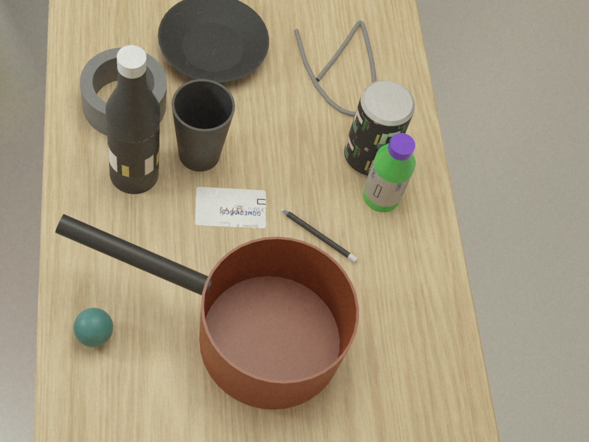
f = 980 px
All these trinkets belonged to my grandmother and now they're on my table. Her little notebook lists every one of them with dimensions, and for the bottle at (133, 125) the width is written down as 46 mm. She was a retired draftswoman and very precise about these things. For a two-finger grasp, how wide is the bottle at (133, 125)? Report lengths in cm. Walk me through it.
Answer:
Actual size = 4.6 cm (your figure)
So the width is 4.6 cm.
